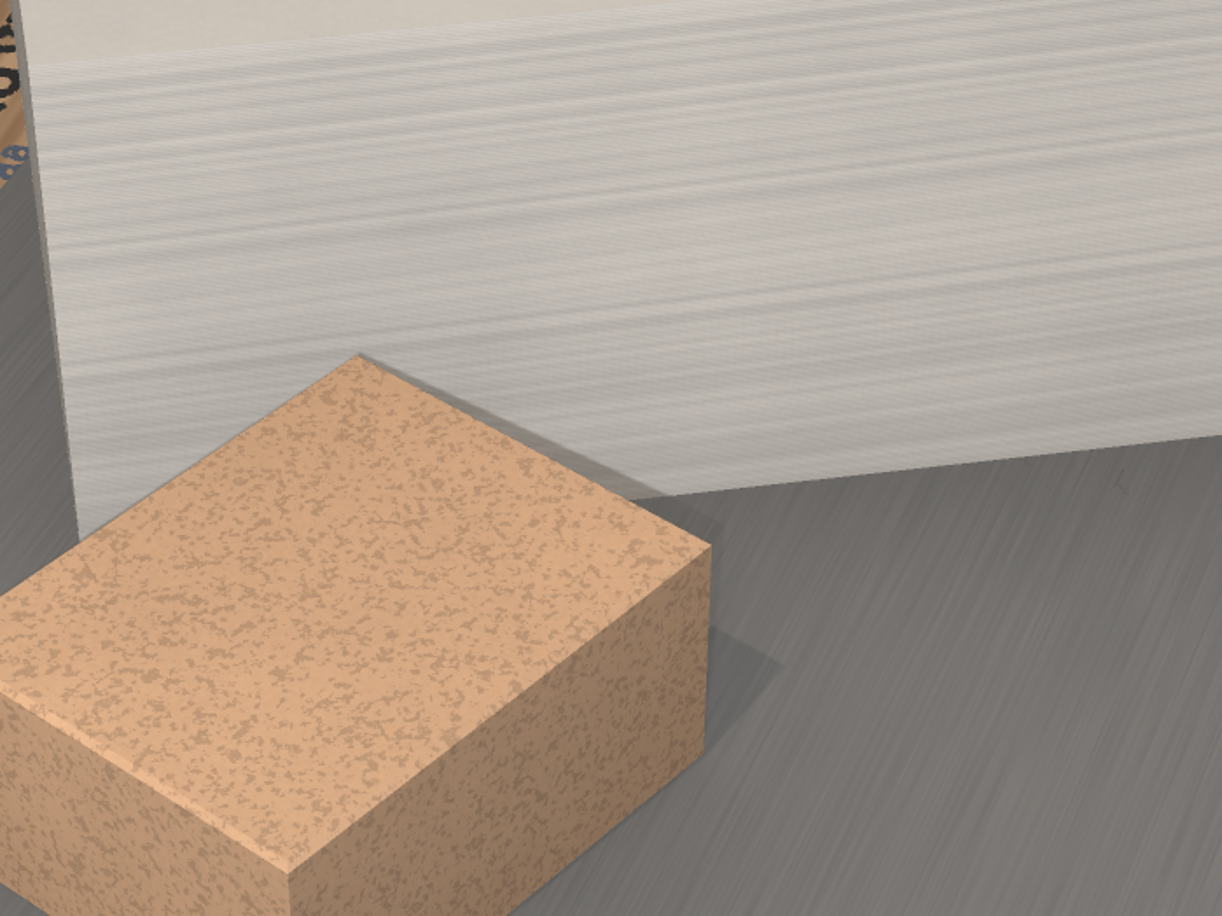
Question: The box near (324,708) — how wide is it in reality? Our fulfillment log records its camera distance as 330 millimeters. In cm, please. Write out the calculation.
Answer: Depth = 33.0 cm (given)
Edge pixels: (52, 915), (585, 478)
Size in pixels = √((585 - 52)² + (915 - 478)²) = 689 px
Focal length ≈ 3780 px
Physical size = depth · size in pixels / focal length = 33.0 · 689 / 3780 = 6.0 cm
